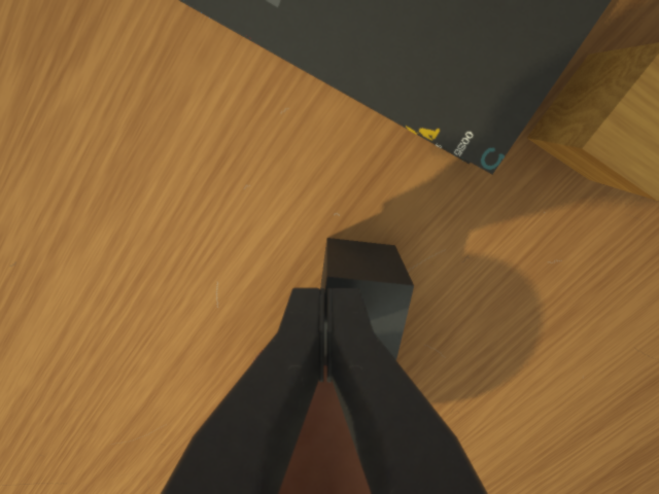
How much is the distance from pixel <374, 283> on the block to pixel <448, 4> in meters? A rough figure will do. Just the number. 0.09
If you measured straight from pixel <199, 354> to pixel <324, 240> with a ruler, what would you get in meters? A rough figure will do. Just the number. 0.09
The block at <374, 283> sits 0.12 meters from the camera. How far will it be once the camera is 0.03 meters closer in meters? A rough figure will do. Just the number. 0.09
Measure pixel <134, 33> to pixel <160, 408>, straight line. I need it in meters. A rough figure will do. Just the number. 0.17
